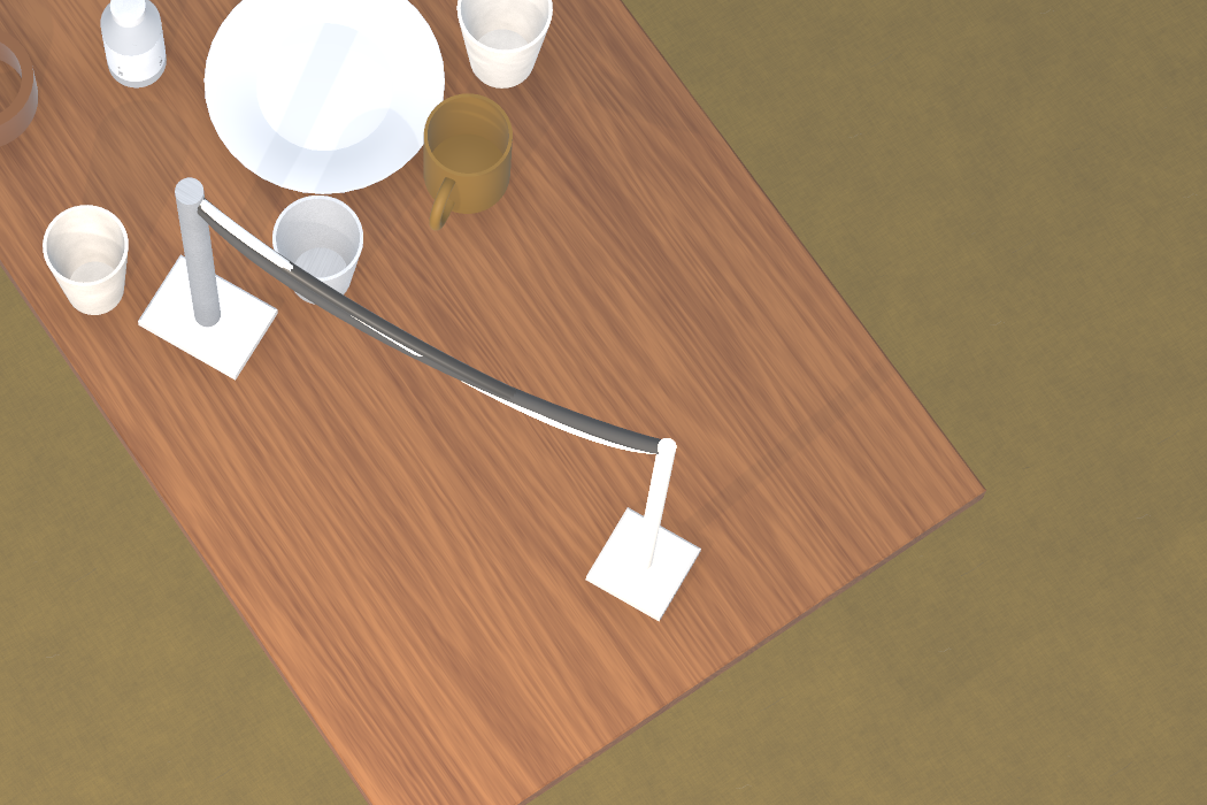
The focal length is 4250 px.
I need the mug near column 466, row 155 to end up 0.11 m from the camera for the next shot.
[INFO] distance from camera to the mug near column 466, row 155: 3.69 m
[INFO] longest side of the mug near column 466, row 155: 0.1 m
